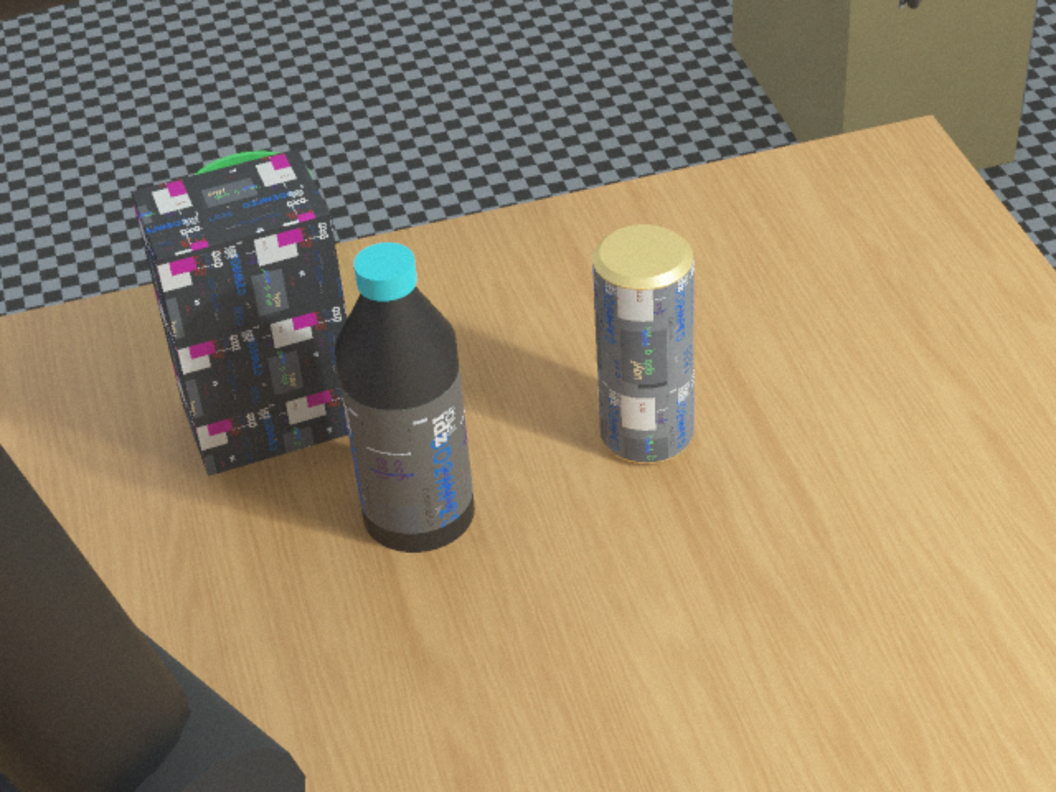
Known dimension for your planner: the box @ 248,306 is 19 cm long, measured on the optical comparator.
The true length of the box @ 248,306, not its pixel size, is 19 cm.
